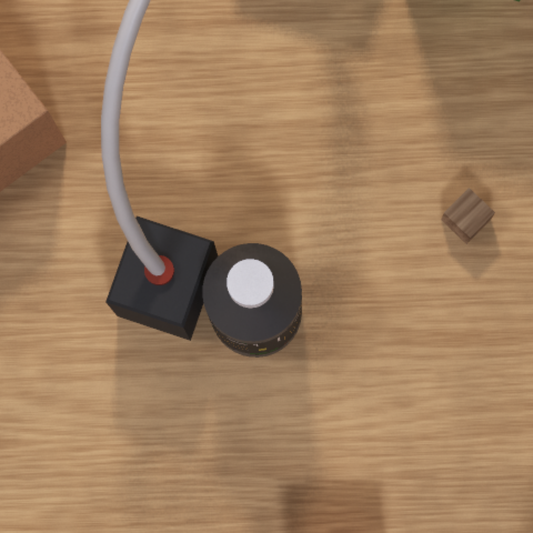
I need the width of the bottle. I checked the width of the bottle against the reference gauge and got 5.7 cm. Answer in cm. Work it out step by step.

Real span ~ 5.7 cm (given)
No estimate is needed, so the answer is 5.7 cm.
